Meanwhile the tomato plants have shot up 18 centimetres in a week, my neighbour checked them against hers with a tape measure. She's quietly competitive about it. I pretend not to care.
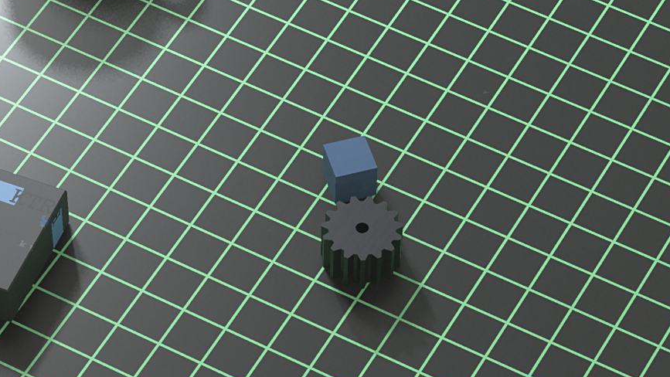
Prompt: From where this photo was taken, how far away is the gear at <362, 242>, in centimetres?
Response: It's 161 centimeters away.

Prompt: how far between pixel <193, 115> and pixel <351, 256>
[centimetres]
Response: 14 centimeters

